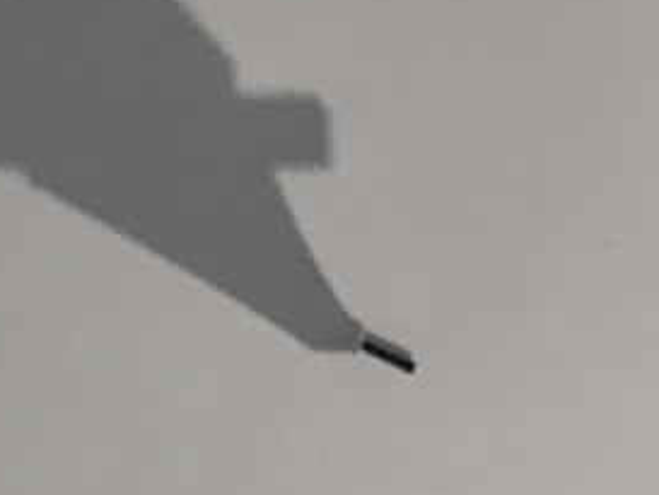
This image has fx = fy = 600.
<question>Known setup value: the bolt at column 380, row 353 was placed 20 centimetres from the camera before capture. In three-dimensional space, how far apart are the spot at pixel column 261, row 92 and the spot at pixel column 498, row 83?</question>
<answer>7.4 centimetres</answer>
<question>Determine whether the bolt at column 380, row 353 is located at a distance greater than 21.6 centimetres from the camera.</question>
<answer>No</answer>
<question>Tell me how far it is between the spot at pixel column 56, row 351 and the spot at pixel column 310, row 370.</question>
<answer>9 centimetres</answer>
